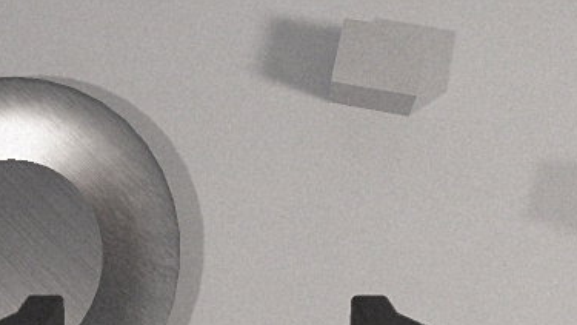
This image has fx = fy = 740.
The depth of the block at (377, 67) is 0.36 m.
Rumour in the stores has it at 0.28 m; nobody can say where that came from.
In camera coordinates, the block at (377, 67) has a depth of 0.36 m.
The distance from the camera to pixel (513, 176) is 0.372 m.
